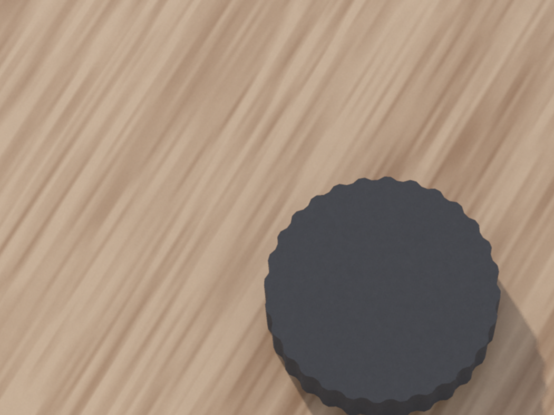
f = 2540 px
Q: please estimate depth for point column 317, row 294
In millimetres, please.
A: I'd say 614 mm.
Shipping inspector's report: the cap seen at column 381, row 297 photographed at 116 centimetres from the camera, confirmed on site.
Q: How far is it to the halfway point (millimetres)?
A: That would be 580 mm.
